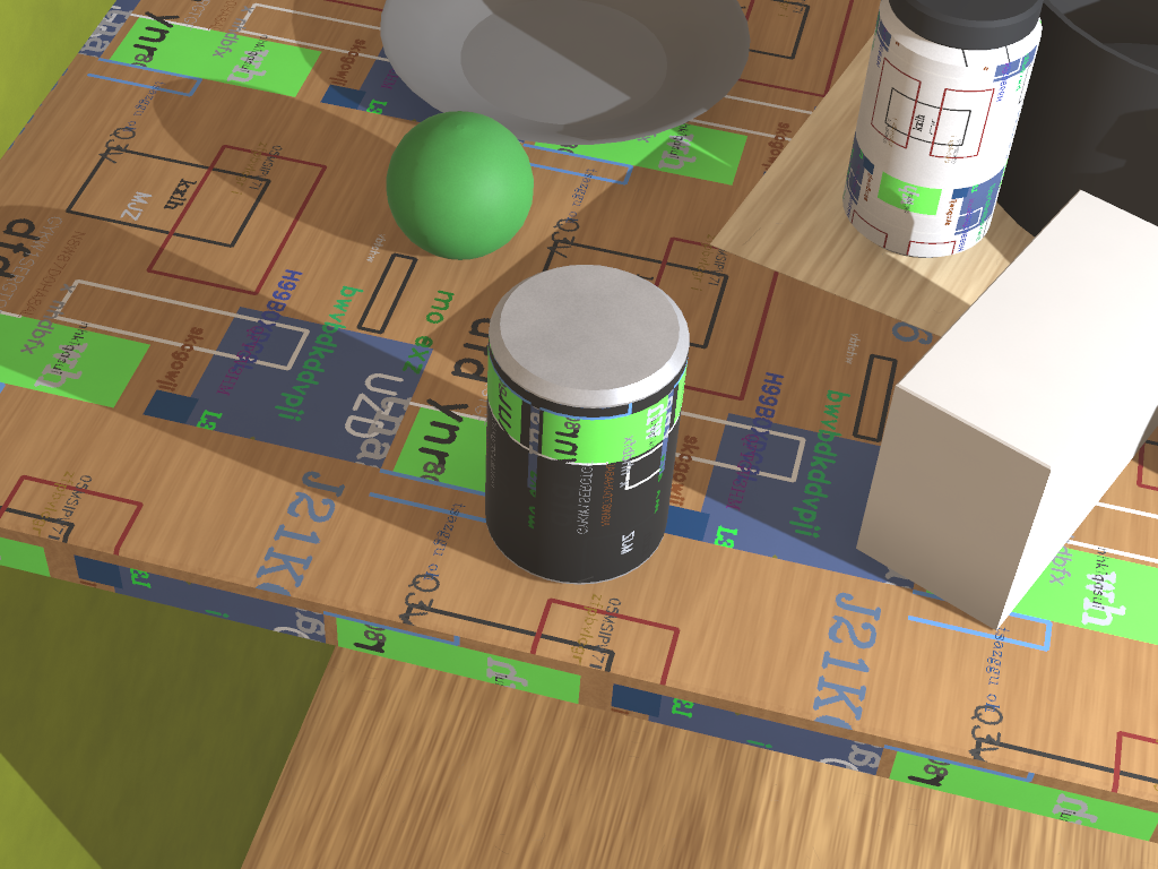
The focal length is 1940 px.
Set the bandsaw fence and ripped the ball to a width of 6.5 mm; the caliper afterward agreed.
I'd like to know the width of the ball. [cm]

It looks closer to 6.5 cm, so I'd double-check that 6.5 mm.

